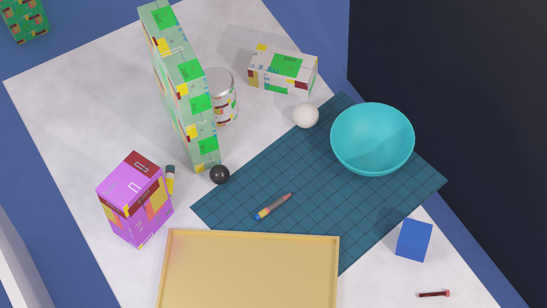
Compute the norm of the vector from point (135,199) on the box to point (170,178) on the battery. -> Around 0.18 metres, point to point.
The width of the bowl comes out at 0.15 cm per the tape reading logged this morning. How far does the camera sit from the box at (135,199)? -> Somewhere near 1.54 metres.
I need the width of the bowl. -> Roughly 0.15 metres. The 0.15 cm figure must have the wrong number or unit.
